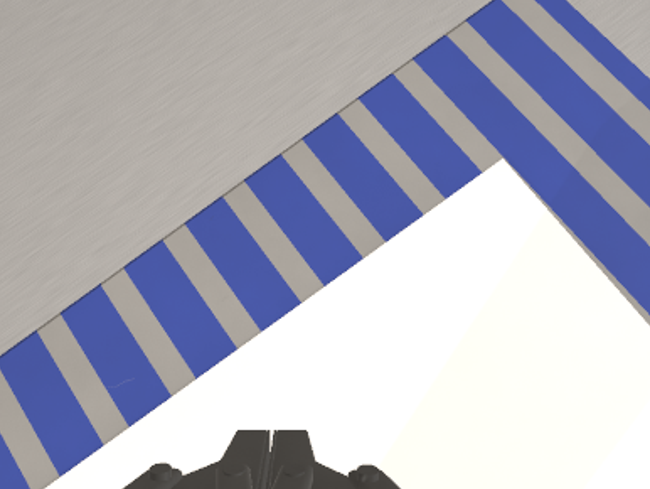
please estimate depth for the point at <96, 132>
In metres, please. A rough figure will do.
1.14

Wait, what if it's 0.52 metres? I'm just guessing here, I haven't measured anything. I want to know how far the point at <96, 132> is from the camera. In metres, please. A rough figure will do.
1.14

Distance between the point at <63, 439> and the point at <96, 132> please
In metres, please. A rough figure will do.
0.94

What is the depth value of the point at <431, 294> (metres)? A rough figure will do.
0.31

